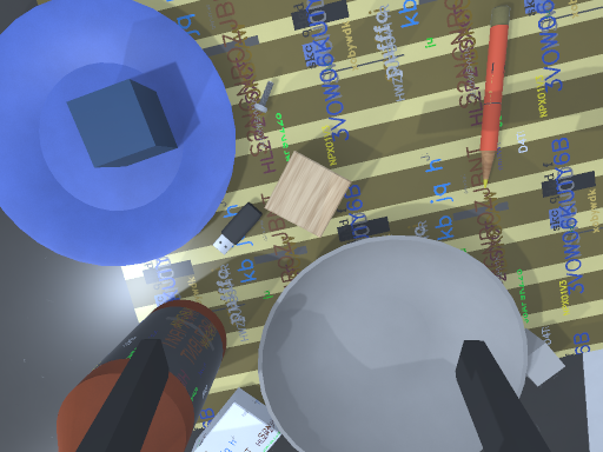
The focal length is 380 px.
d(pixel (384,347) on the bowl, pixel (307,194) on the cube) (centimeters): 14.6
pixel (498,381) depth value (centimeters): 9.3
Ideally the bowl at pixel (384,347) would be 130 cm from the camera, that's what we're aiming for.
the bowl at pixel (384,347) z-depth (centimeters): 30.3
